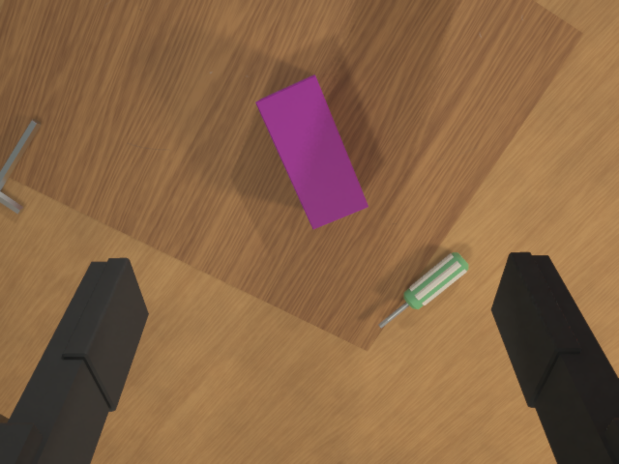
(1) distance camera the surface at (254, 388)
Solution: 0.483 m.
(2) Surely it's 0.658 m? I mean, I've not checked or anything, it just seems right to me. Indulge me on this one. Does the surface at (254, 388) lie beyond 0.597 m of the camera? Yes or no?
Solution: No.
